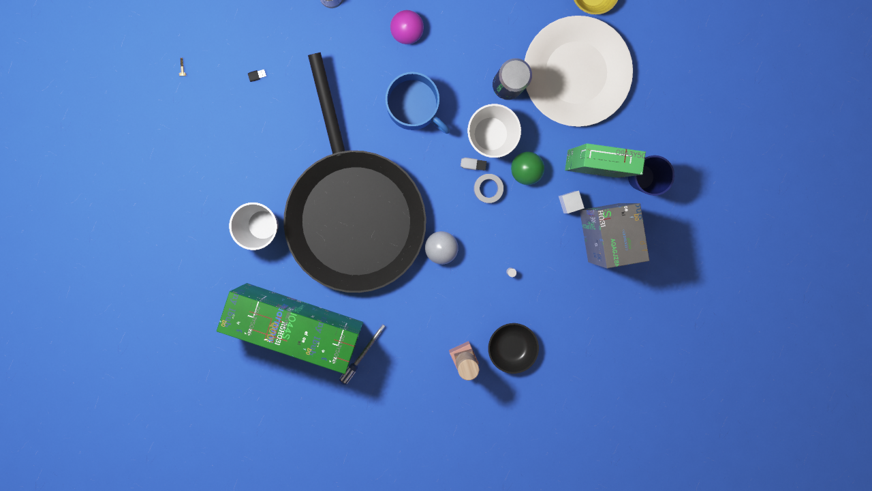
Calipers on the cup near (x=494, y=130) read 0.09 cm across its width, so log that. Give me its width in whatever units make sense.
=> That 0.09 cm doesn't fit this picture. I'd estimate 0.09 m.
